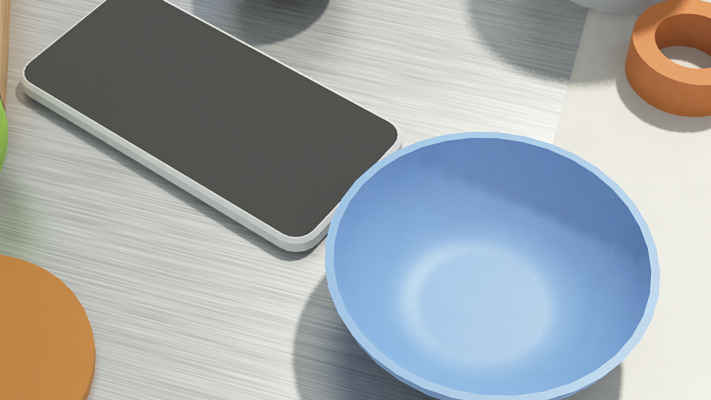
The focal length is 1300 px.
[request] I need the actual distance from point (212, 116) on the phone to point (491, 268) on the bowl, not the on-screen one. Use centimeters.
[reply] Somewhere around 12.8 centimetres.
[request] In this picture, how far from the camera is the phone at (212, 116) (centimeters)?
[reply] It's 51.9 centimetres away.
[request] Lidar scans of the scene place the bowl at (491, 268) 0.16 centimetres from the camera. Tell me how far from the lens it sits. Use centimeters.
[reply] 0.16 centimetres can't be right. It looks like about 47.9 centimetres.
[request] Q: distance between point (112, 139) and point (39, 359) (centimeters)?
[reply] The distance is about 10 centimetres.
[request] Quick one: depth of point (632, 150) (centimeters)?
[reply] Depth: 52.1 centimetres.
